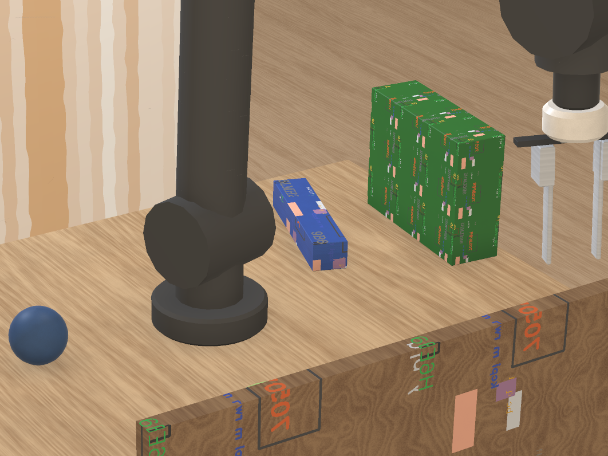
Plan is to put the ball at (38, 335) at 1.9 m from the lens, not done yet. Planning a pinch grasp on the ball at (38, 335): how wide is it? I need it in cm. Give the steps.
Distance ≈ 221.7 cm
Edge pixels: (8, 335), (67, 335)
Size in pixels = 67 - 8 = 59 px
Focal length ≈ 1990 px
Real size = distance × size in pixels / focal length = 221.7 × 59 / 1990 = 6.6 cm
